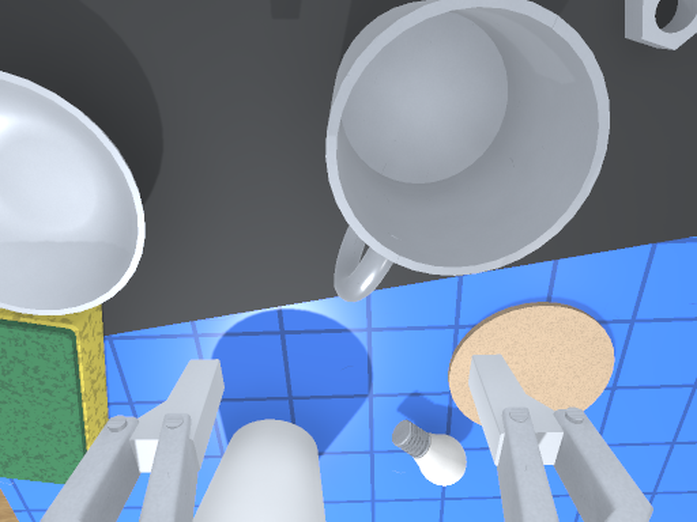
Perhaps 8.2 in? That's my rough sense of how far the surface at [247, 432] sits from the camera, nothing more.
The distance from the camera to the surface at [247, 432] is 11.6 in.
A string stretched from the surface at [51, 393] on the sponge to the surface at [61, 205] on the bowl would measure 3.8 in.
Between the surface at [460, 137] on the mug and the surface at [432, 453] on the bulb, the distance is 7.2 in.
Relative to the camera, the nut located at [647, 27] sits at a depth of 7.4 in.
